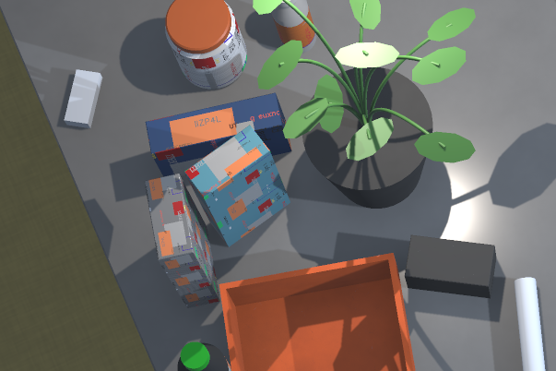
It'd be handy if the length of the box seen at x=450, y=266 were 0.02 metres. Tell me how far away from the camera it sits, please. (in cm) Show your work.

Physical span ~ 9.9 cm
Edges: (407, 261), (493, 272)
Span in pixels = sqrt((493 - 407)**2 + (272 - 261)**2) = 87 px
Focal length ~ 2340 px
Depth = focal length * physical span / span in pixels = 2340 * 9.9 / 87 = 266.3 cm
